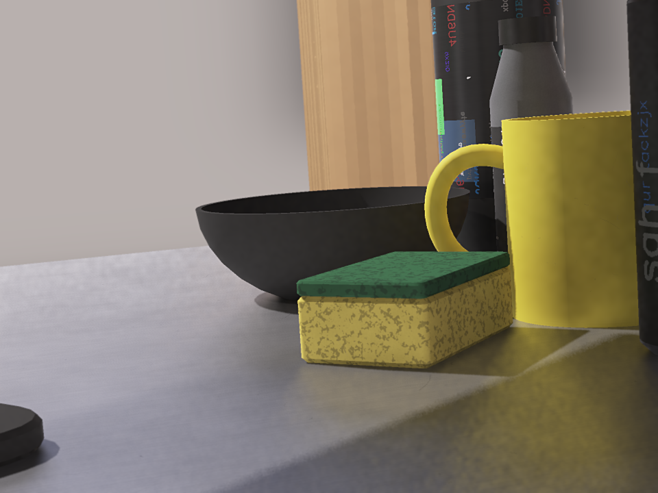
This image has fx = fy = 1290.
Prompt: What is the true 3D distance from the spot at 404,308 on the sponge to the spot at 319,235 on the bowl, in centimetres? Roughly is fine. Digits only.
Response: 14

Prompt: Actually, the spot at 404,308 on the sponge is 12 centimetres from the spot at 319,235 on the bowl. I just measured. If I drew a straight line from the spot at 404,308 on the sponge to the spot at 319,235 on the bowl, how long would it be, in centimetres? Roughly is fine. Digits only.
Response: 12

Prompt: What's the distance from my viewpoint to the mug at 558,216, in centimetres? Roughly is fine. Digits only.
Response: 46

